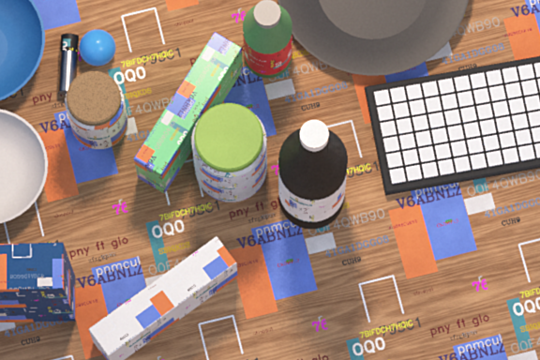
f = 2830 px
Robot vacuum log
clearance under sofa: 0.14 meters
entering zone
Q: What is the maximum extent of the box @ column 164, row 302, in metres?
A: 0.18 meters.
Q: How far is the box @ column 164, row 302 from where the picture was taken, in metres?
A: 3.16 meters.
